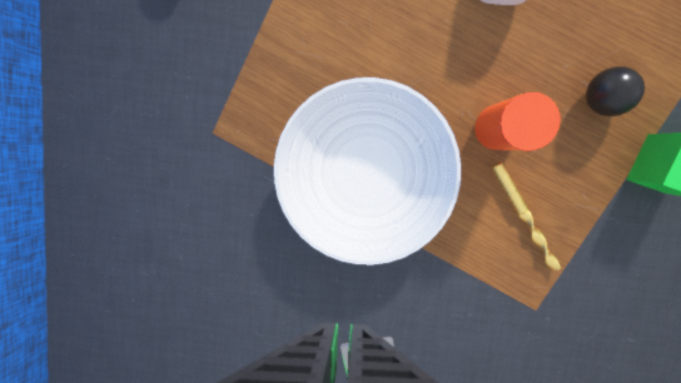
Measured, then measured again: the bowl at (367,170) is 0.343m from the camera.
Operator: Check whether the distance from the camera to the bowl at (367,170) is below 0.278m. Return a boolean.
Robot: False
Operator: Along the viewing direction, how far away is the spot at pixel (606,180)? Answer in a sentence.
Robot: The range from the camera to the spot at pixel (606,180) is 0.322m.
